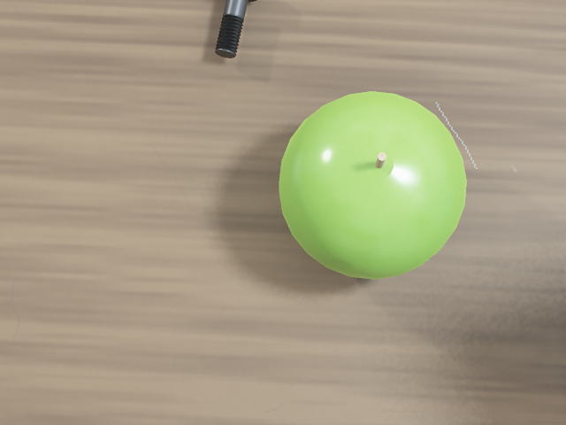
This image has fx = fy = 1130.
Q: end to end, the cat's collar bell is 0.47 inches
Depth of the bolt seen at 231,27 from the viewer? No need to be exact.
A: The bolt seen at 231,27 is at a depth of 16 inches.
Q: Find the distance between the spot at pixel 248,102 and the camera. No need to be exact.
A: The depth of the spot at pixel 248,102 is 16 inches.
